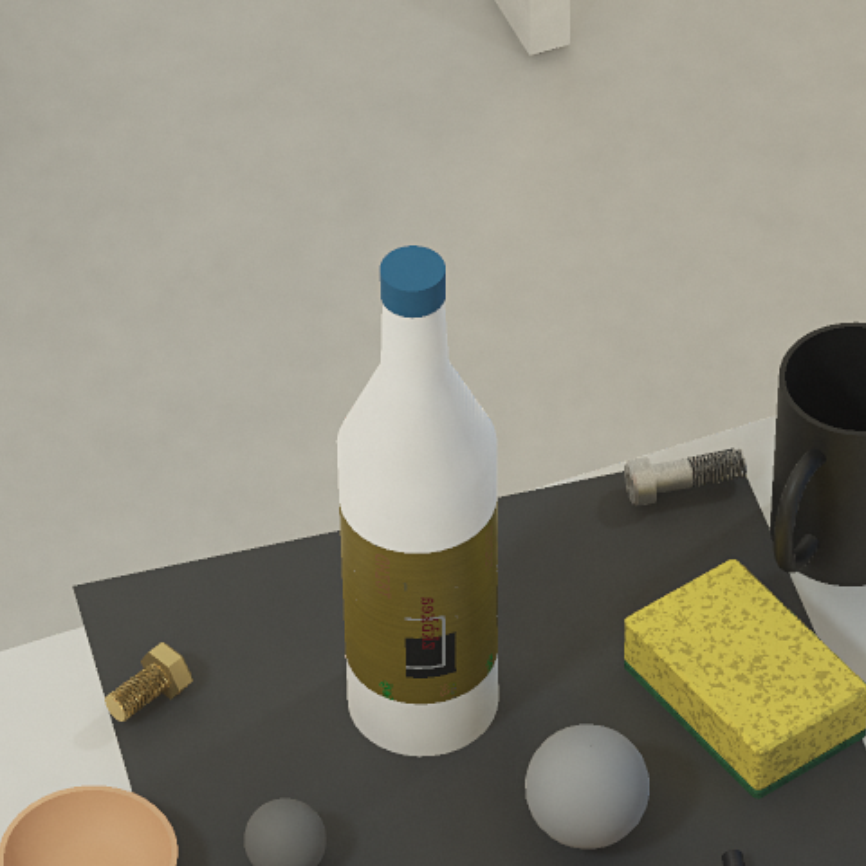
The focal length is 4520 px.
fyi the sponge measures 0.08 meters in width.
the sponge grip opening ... 0.08 meters
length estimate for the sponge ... 0.12 meters
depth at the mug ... 2.29 meters
